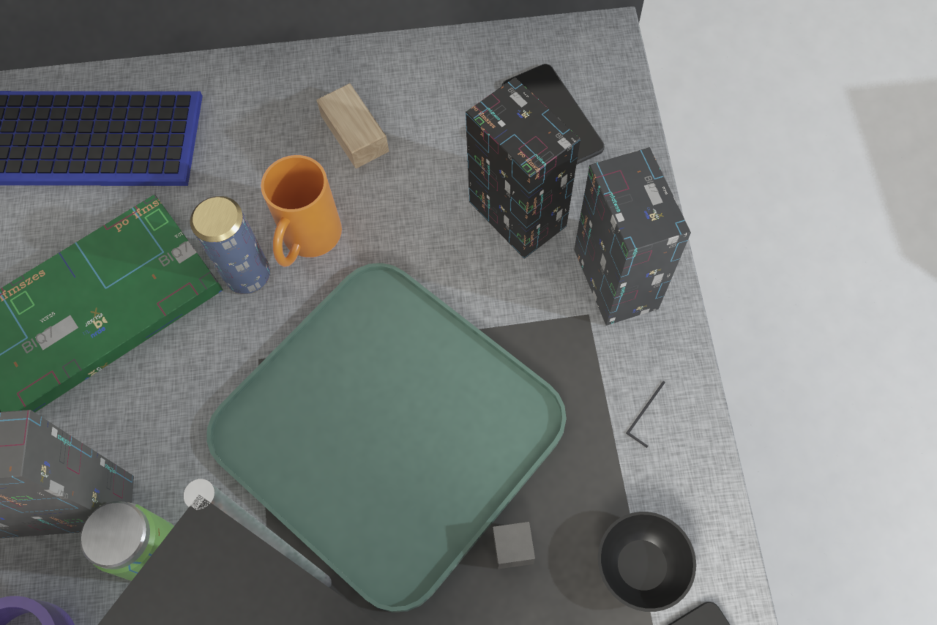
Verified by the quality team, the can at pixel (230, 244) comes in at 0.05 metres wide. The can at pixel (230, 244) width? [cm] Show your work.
True span ≈ 5.0 cm (given)
So the width is 5.0 cm.
